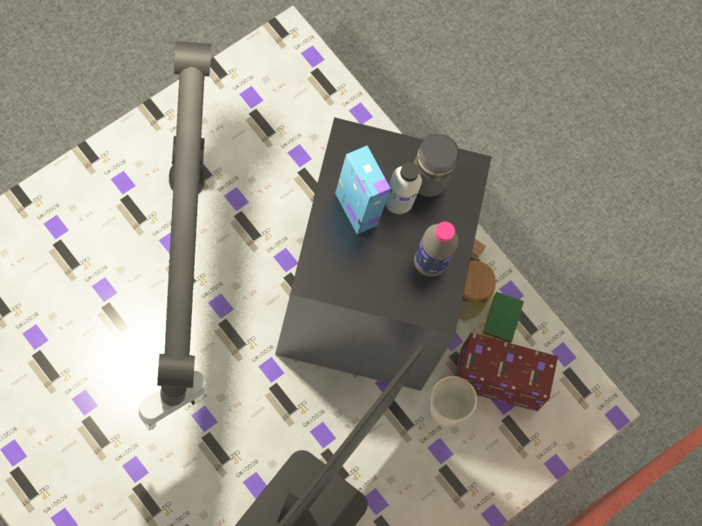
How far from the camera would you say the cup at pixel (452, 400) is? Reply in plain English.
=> The cup at pixel (452, 400) sits about 9.6 feet away.
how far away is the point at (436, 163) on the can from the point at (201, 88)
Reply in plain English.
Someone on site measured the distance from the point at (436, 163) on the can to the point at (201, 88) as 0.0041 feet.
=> 0.0041 feet can't be right. It looks like about 1.3 feet.
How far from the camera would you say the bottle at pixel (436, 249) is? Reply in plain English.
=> Depth: 8.2 feet.
